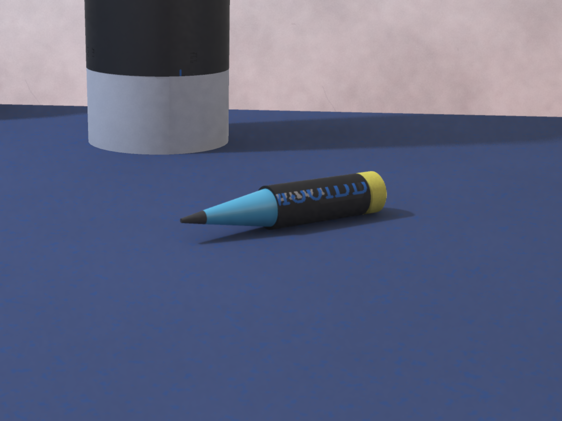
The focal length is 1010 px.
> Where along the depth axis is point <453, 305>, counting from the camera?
315 mm.
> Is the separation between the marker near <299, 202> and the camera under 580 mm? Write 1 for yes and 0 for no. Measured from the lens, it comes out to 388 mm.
1
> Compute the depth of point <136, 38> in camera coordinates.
504 mm.
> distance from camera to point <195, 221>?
371 mm.
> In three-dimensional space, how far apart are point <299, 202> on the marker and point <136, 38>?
163 mm.
